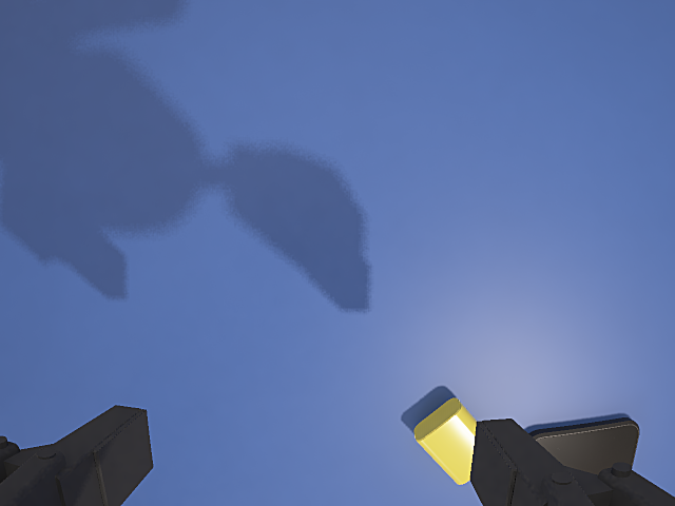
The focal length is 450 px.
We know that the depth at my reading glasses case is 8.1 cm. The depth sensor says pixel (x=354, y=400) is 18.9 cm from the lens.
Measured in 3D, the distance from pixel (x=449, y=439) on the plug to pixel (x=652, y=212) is 14.4 cm.
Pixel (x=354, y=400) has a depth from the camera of 18.9 cm.
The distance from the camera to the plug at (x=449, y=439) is 17.1 cm.
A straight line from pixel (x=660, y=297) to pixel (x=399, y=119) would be 15.5 cm long.
